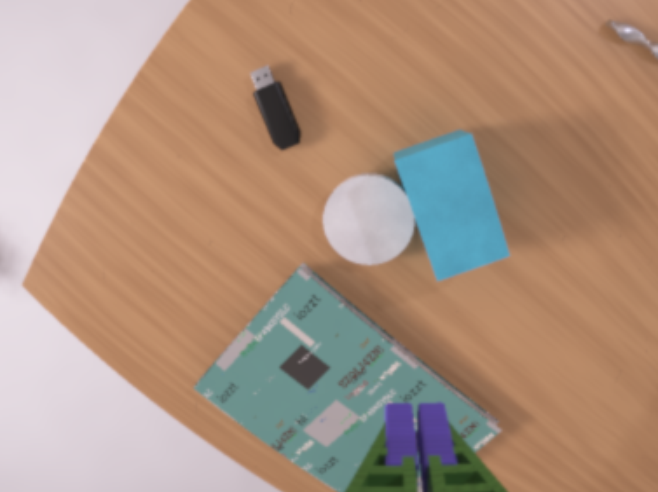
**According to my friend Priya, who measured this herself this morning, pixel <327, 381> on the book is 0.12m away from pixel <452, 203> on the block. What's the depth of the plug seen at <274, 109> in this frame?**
0.228m.

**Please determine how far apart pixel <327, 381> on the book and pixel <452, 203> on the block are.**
0.12m.

